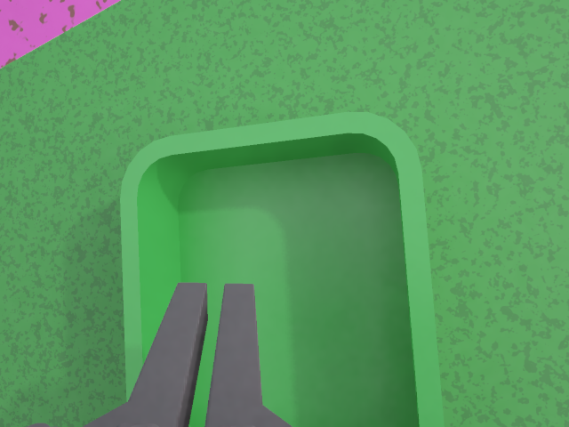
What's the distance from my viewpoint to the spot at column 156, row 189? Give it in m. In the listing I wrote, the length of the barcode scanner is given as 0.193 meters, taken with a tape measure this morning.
0.183 meters
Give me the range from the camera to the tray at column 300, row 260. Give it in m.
0.188 meters
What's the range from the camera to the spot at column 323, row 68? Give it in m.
0.194 meters
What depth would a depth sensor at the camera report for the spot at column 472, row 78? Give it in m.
0.181 meters
